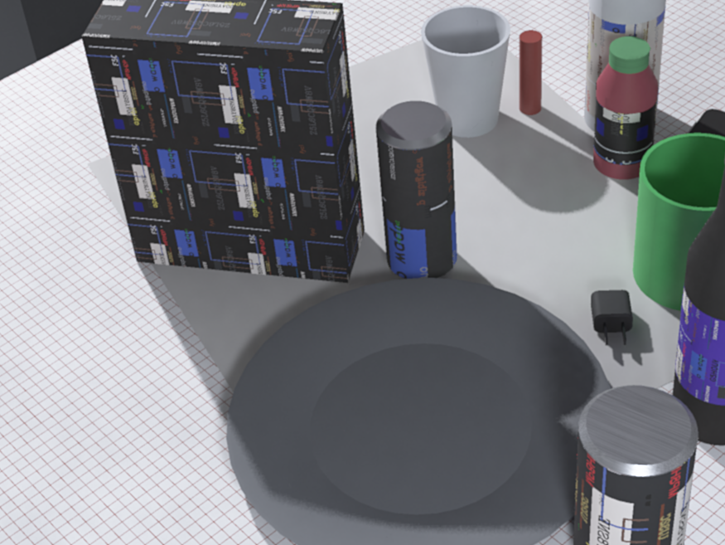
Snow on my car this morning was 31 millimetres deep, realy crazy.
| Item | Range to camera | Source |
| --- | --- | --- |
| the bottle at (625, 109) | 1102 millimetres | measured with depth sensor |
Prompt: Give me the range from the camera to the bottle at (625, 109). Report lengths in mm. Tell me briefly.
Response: The camera is 1102 millimetres from the bottle at (625, 109).

